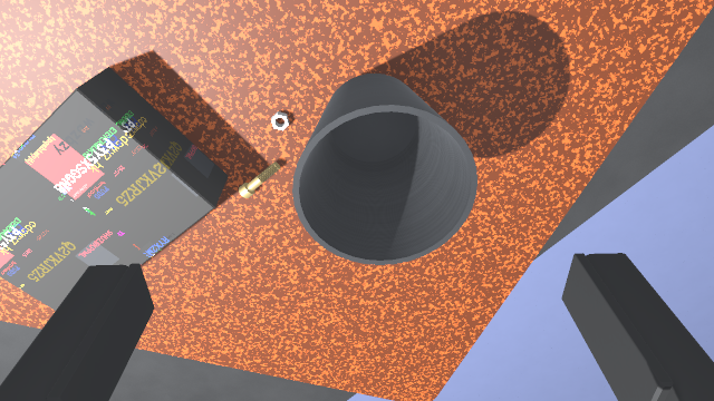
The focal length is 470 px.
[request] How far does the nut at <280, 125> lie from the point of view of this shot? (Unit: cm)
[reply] The camera is 29.2 cm from the nut at <280, 125>.
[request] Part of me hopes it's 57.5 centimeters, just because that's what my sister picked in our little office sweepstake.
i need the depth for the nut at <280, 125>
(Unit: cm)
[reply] The depth is 29.2 cm.
